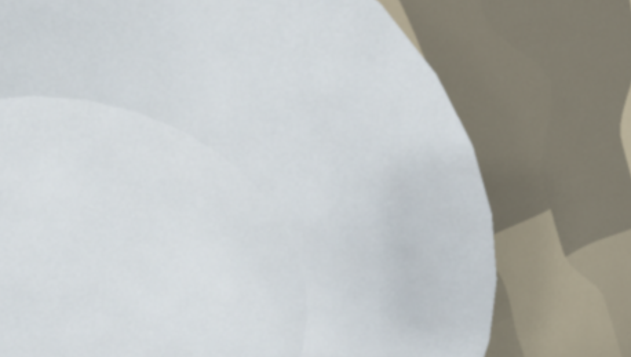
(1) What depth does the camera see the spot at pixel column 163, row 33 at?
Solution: 11.3 centimeters
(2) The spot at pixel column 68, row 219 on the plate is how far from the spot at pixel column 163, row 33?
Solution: 4.9 centimeters
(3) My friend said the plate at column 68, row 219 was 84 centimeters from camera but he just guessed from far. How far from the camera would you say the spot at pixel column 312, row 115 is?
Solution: 12.4 centimeters
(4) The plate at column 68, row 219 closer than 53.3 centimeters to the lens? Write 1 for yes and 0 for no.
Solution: 1
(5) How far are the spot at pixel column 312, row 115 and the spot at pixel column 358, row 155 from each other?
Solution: 1.4 centimeters
